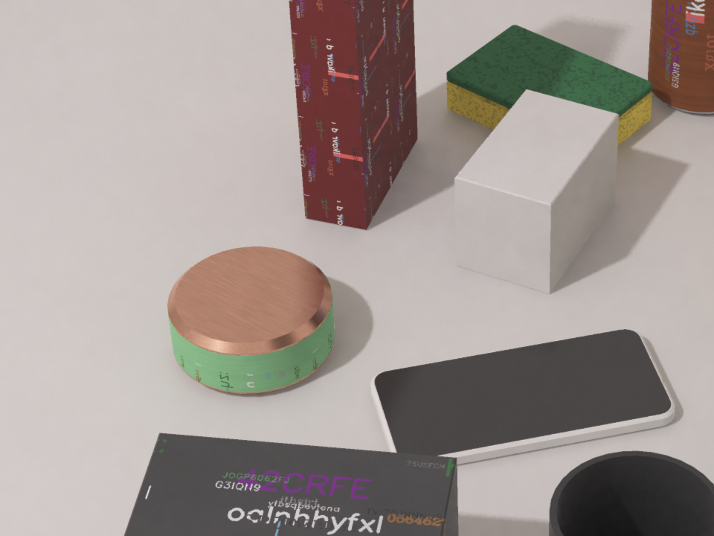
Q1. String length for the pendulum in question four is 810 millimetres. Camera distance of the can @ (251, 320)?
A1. 1080 millimetres

